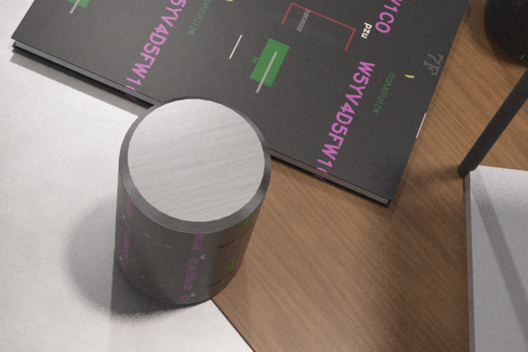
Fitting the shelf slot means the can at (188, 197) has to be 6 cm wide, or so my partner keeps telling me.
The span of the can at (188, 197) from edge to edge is 7 cm.
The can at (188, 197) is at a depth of 50 cm.
